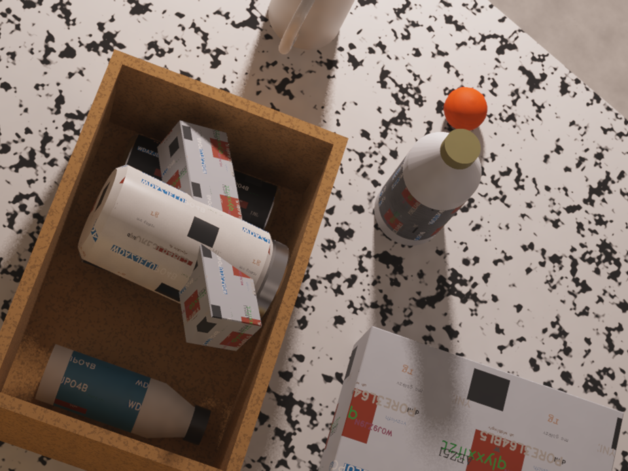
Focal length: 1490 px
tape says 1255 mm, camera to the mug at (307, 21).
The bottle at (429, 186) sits 1160 mm from the camera.
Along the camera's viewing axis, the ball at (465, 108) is 1277 mm out.
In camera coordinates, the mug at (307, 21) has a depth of 1255 mm.
